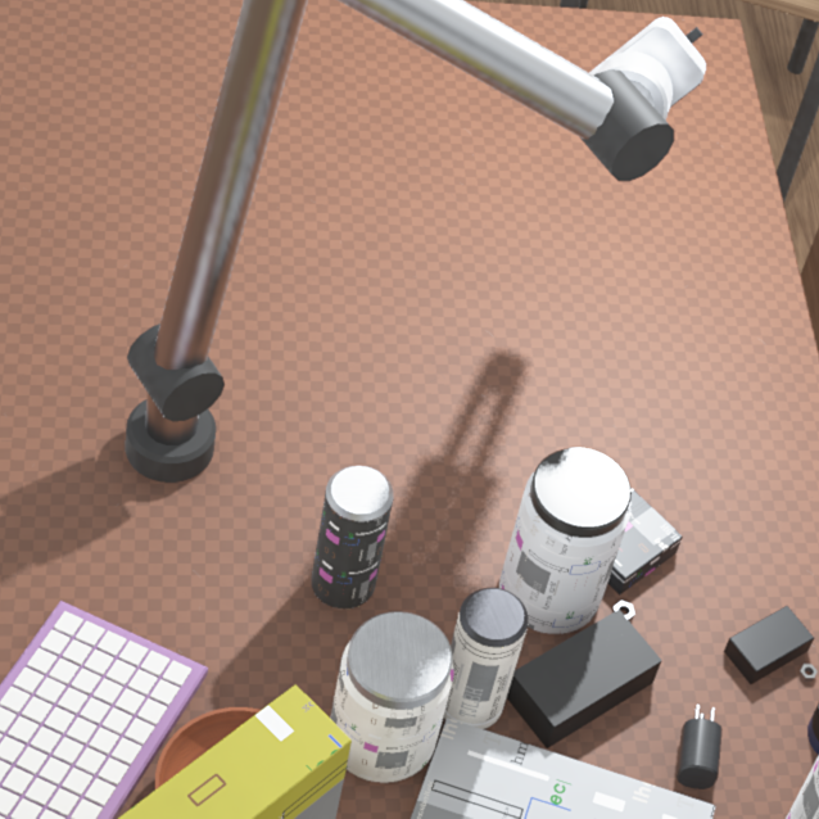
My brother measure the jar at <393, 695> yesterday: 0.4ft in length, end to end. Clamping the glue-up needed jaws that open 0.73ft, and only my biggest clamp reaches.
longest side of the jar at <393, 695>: 0.4ft
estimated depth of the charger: 5ft
